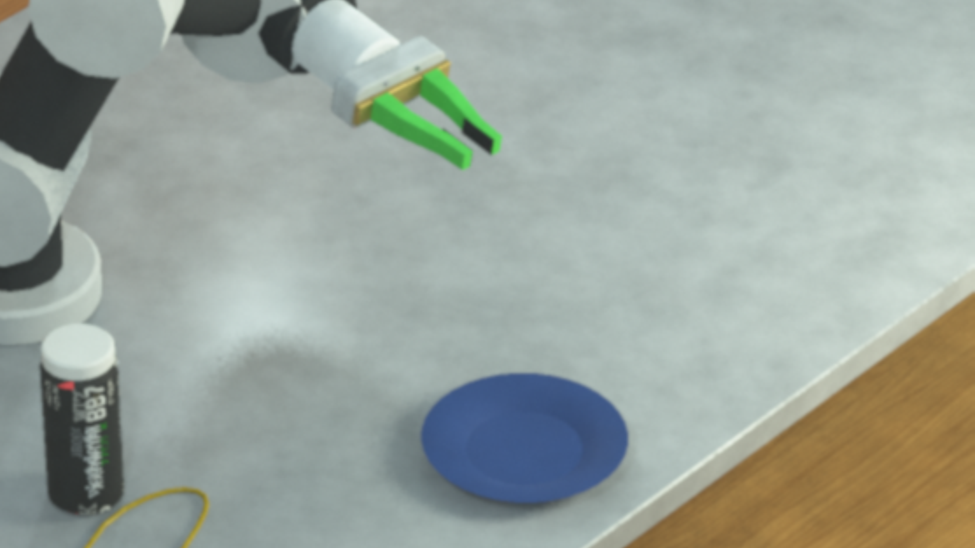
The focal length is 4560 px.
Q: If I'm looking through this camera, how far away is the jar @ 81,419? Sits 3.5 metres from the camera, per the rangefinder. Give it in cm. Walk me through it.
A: Depth ≈ 350.0 cm (your figure)
So the depth is 350.0 cm.
